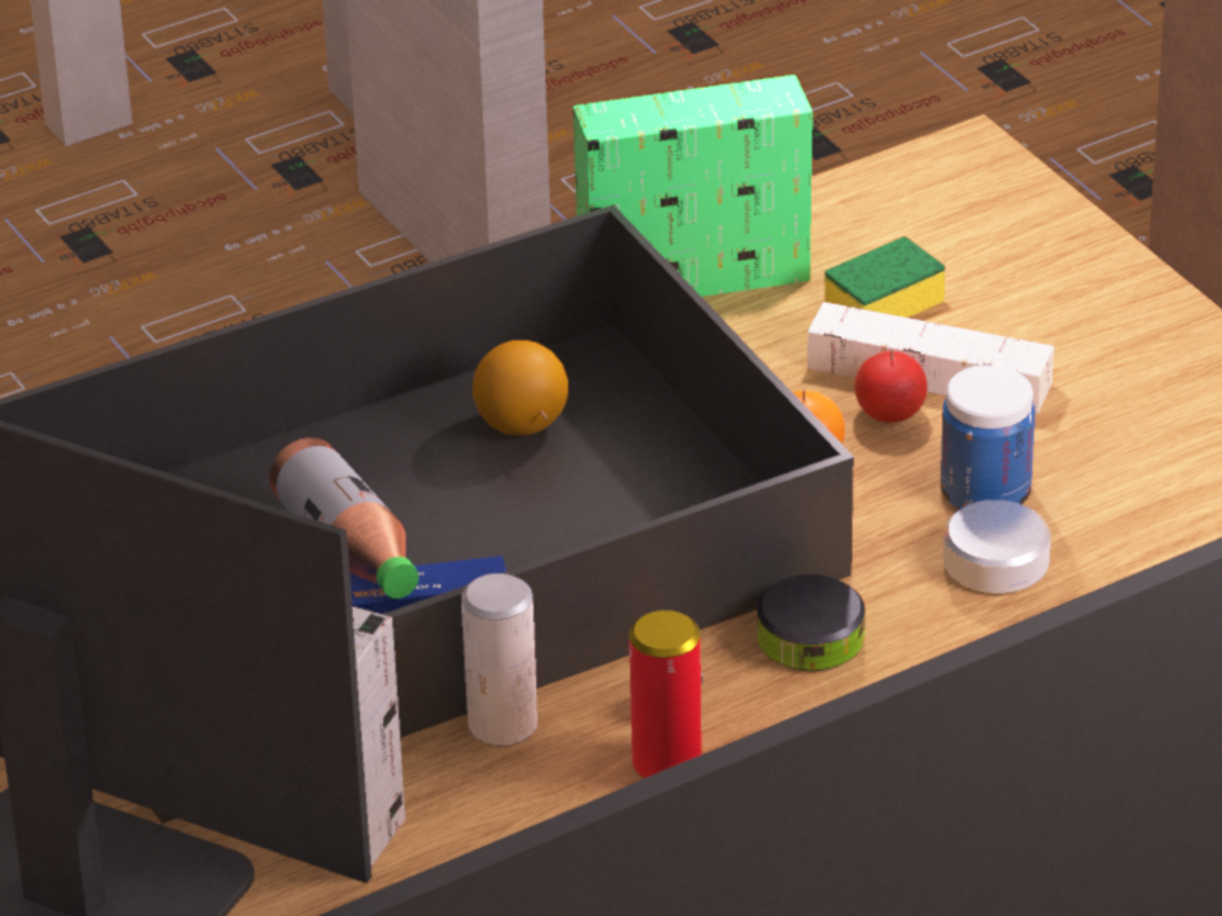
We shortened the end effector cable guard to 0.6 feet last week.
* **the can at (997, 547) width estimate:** 0.3 feet
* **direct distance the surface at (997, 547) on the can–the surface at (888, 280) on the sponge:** 1.2 feet
